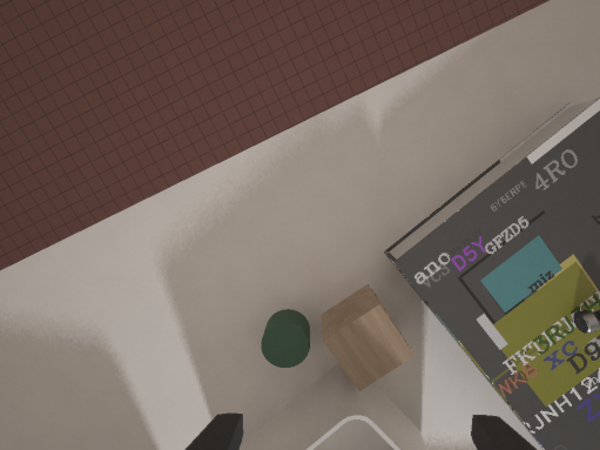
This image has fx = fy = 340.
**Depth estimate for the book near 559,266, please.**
18.1 cm.

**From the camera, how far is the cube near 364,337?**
18.1 cm.

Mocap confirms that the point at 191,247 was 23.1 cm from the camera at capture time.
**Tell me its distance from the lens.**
23.1 cm.

